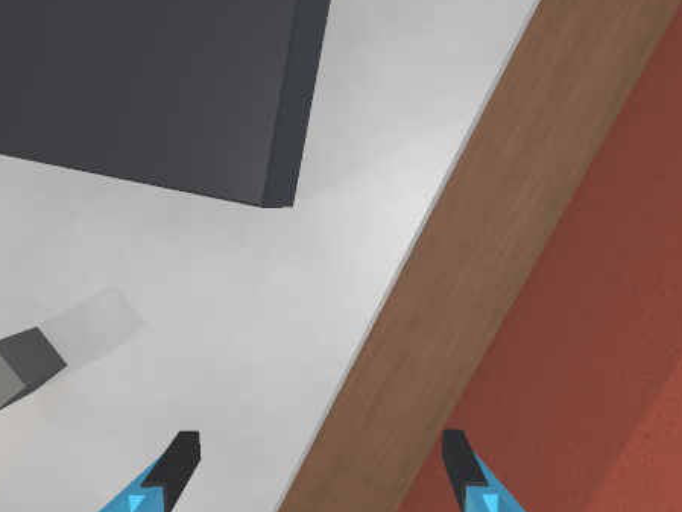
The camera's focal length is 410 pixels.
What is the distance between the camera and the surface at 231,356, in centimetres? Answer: About 16.2 cm.
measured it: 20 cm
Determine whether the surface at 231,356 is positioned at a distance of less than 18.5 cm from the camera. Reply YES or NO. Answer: NO.
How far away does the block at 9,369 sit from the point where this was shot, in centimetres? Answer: About 18.4 cm.
